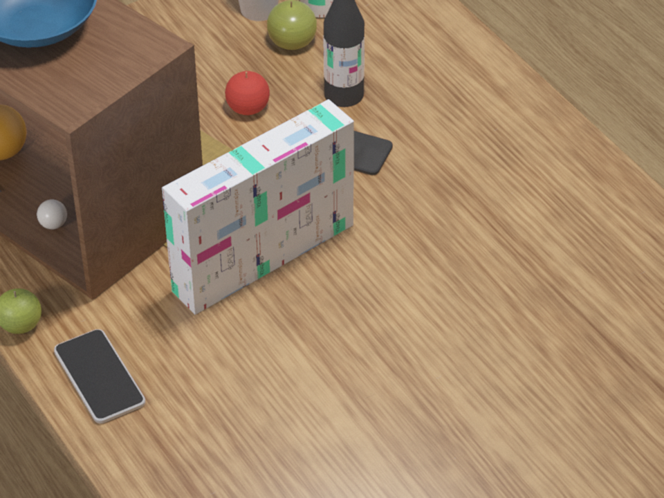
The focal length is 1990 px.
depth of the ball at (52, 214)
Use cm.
275 centimeters.

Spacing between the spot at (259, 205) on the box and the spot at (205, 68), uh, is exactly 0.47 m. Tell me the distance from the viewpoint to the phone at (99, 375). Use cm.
263 centimeters.

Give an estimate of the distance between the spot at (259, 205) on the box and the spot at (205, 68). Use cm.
47 centimeters.

